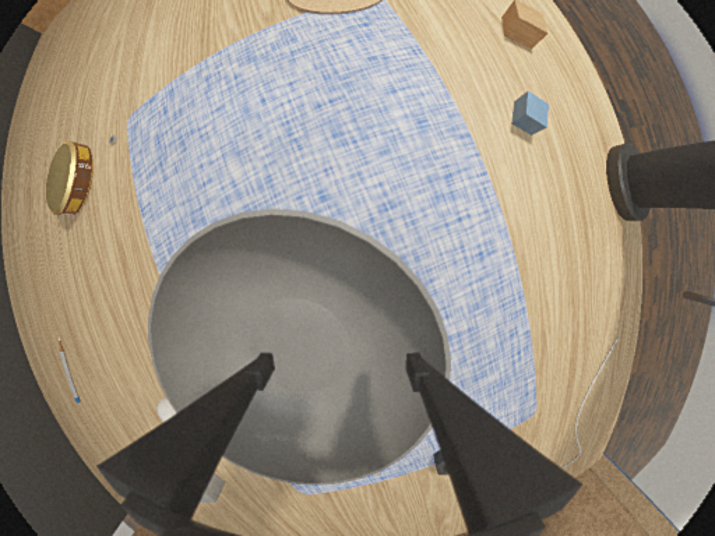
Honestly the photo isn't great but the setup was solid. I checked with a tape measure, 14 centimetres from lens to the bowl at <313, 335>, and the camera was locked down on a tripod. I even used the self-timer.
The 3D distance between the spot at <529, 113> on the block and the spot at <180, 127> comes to 21.9 centimetres.
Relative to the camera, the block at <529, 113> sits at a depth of 11.1 centimetres.
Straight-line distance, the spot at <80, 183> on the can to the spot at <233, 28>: 17 centimetres.
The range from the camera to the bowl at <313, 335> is 14 centimetres.
